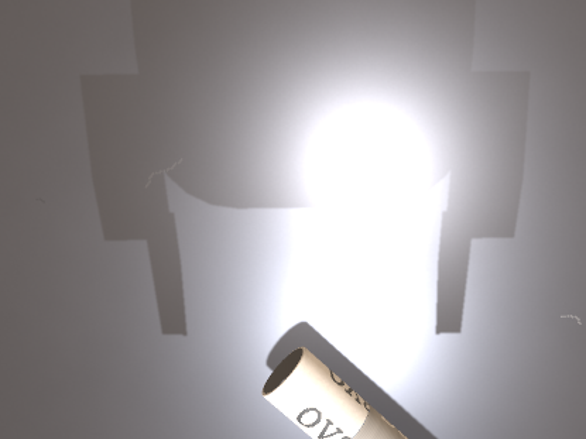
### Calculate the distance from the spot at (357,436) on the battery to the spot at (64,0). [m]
Approximately 0.141 metres.

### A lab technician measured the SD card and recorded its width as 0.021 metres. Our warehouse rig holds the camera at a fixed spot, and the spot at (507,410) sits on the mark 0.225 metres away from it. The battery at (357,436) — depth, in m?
Approximately 0.212 metres.

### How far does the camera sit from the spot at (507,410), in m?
0.225 metres.

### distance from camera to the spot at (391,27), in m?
Approximately 0.197 metres.

